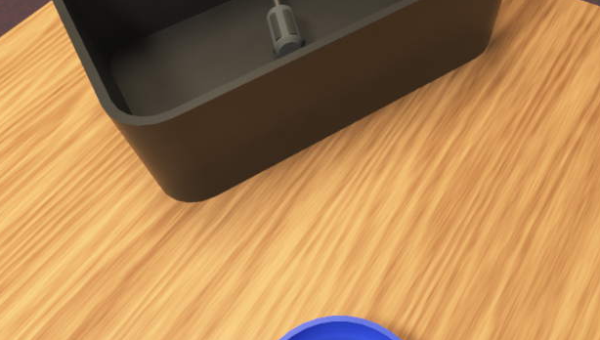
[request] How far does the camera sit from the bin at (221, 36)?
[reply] 0.396 meters
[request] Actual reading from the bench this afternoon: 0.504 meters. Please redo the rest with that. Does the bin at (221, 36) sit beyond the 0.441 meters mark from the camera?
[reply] yes
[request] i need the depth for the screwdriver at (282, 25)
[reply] 0.458 meters
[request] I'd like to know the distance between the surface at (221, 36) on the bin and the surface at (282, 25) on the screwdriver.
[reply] 0.082 meters
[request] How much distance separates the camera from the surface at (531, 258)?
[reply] 0.343 meters
